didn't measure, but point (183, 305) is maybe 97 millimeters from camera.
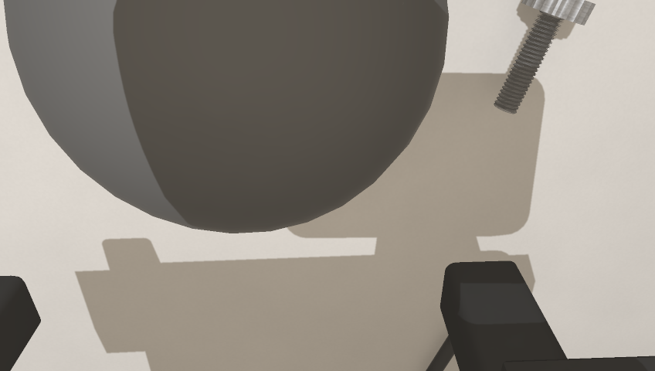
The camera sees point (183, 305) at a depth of 155 millimeters.
